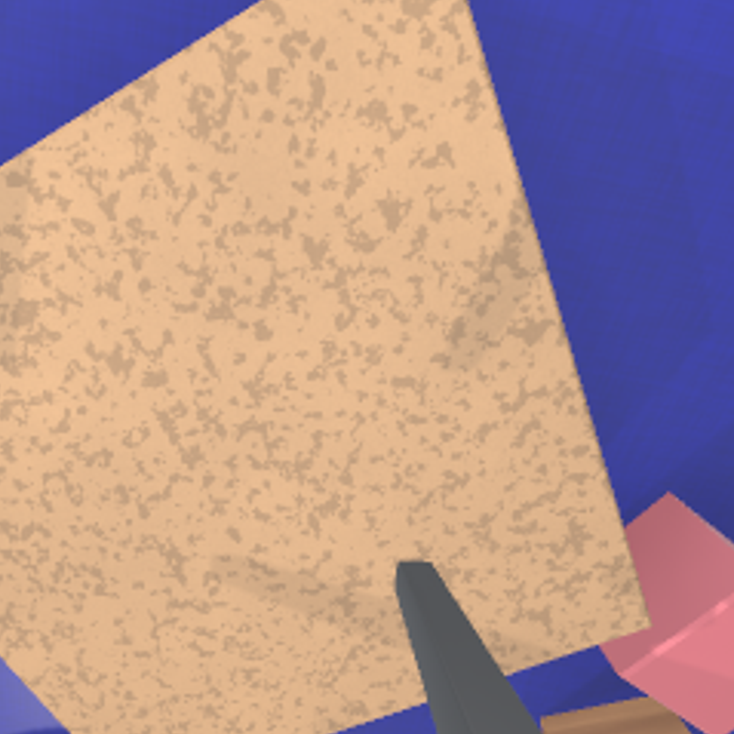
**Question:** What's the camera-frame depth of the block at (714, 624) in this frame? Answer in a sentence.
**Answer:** It's roughly 0.212 m from the lens.

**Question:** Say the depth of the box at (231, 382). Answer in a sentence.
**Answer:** It's 0.144 m away.

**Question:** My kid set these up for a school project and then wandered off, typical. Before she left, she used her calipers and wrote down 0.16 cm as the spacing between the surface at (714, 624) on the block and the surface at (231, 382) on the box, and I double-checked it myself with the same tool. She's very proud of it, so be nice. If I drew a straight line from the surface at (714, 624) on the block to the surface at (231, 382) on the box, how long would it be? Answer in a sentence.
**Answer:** Roughly 0.16 m. The 0.16 cm figure must have the wrong number or unit.

